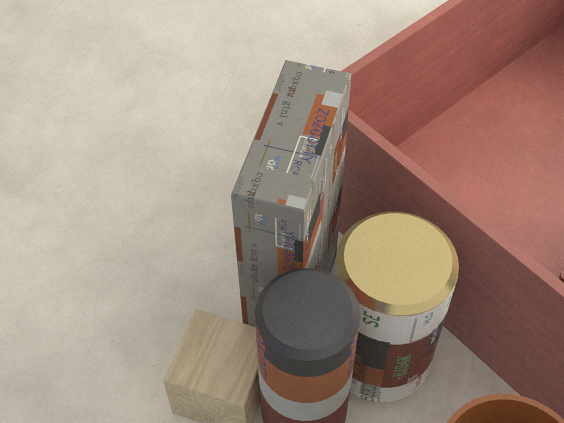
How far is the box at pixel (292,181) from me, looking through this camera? 42.2 cm
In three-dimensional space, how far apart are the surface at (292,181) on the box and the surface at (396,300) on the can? 8.6 cm
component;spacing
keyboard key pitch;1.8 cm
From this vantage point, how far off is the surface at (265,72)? 71.4 cm
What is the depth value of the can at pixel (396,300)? 45 cm
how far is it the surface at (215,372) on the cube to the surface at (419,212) 15.3 cm
